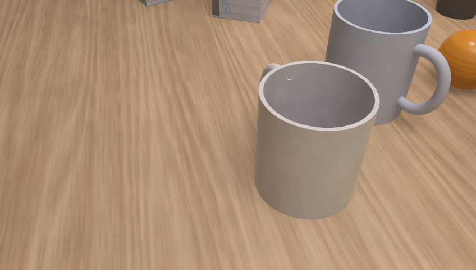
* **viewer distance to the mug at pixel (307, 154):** 0.264 meters.
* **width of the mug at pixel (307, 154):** 0.075 meters.
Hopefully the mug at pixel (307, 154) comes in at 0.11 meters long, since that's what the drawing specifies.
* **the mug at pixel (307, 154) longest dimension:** 0.117 meters.
